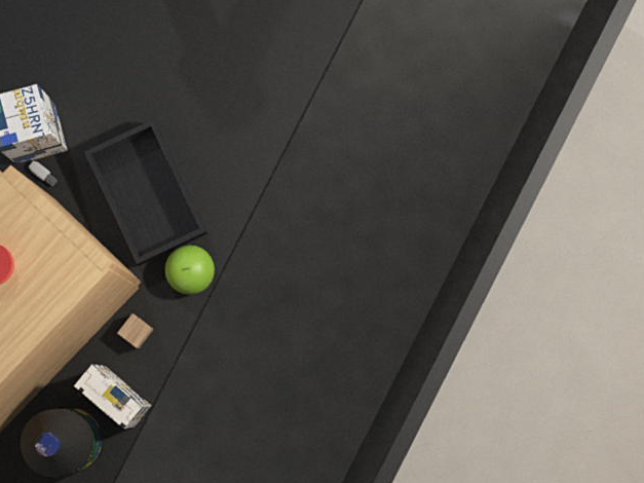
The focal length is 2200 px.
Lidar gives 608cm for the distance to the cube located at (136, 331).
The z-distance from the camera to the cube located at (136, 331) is 608cm.
